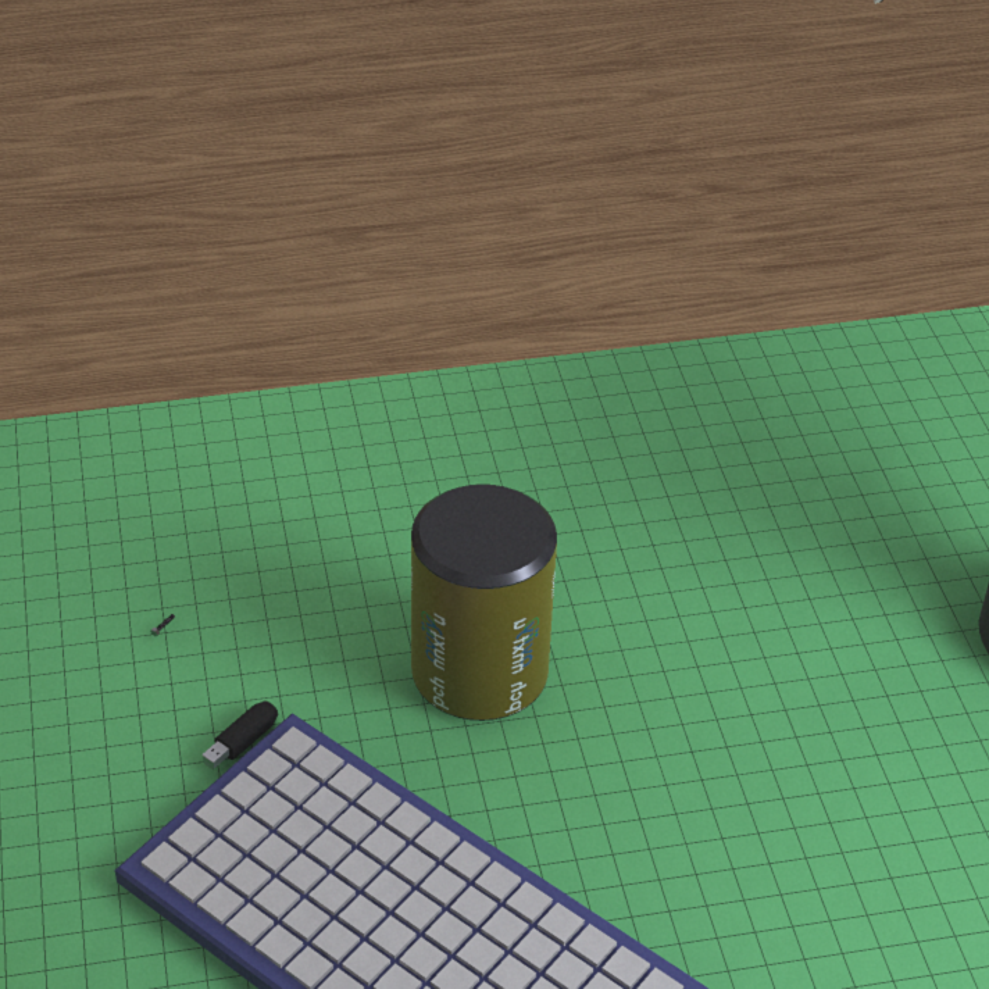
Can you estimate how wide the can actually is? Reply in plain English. The span of the can from edge to edge is 2.8 inches.
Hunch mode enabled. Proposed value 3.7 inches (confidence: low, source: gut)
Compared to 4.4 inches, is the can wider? No.
